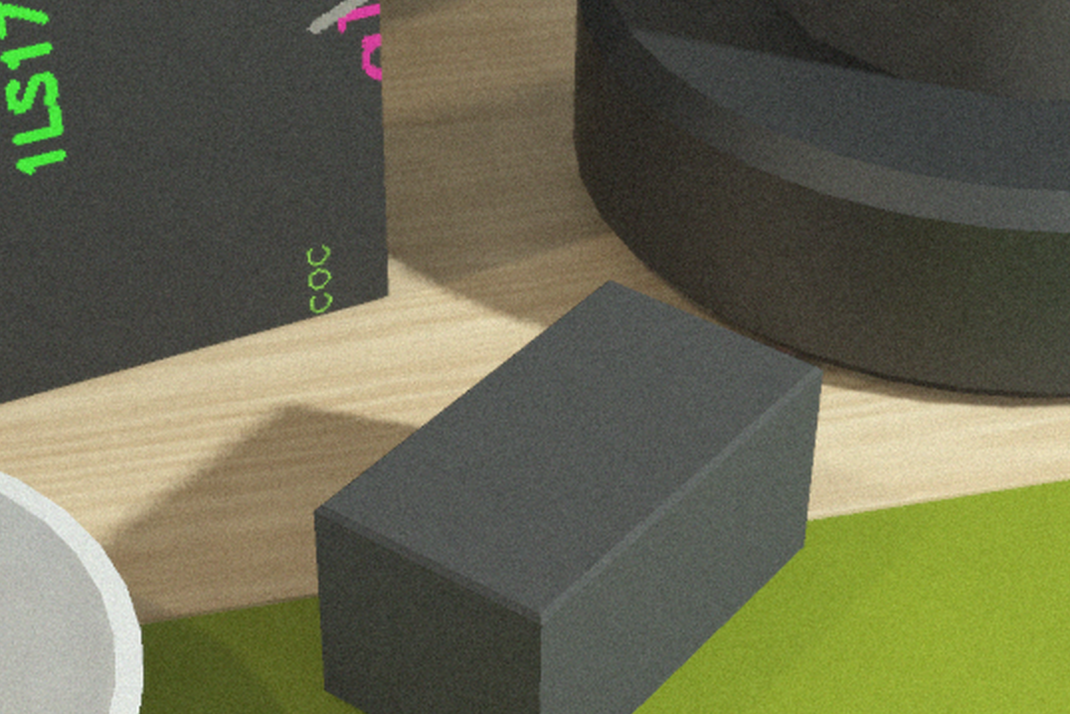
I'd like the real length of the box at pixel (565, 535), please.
6.8 cm.
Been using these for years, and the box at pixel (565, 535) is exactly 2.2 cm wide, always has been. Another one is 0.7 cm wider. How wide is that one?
2.9 cm.
